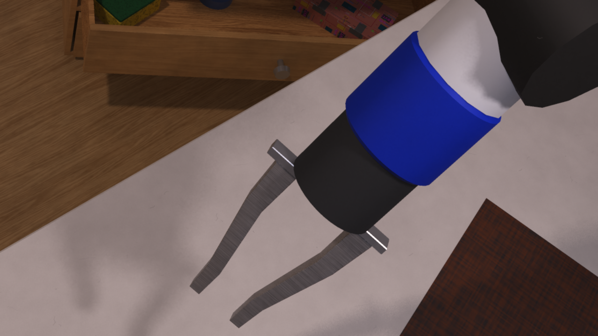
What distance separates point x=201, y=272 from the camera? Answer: Approximately 668 mm
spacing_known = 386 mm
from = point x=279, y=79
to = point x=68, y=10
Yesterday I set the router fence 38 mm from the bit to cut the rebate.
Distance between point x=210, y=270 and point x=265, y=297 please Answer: Approximately 43 mm
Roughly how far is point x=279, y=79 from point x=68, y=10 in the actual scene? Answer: 386 mm
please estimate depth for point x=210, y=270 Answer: Approximately 698 mm
